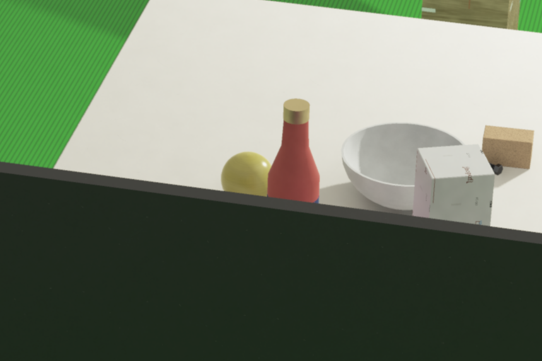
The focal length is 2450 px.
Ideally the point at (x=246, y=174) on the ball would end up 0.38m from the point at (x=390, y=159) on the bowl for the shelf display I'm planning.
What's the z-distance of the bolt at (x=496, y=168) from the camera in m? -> Roughly 3.09m
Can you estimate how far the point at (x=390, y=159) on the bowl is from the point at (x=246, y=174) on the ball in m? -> Roughly 0.21m
